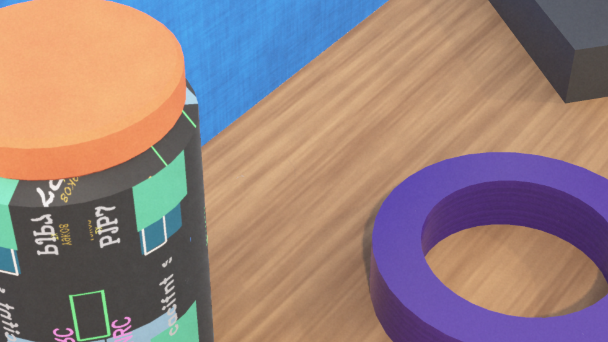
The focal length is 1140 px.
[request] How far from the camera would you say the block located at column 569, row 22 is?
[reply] 54.4 cm
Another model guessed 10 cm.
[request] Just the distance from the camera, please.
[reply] 54.4 cm
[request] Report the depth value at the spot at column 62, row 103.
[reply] 32 cm
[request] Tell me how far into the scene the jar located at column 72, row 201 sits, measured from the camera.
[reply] 31.7 cm
